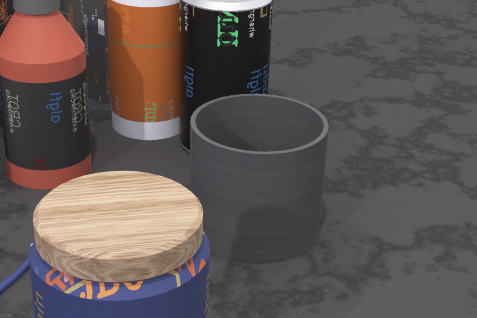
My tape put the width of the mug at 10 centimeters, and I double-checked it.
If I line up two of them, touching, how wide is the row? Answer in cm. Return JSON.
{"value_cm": 20}

